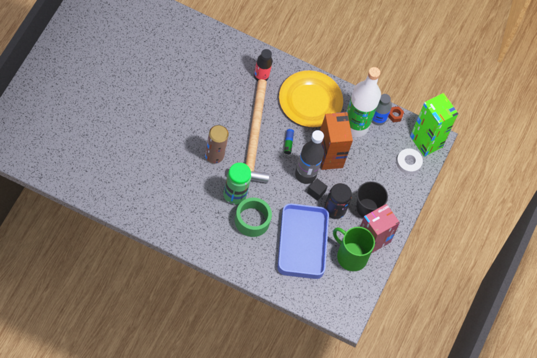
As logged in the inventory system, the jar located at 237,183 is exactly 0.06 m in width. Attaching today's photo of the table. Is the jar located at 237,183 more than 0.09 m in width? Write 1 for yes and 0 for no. 0
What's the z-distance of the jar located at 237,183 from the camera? The range from the camera to the jar located at 237,183 is 4.3 m.
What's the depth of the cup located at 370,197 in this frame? The distance between the lens and the cup located at 370,197 is 4.45 m.
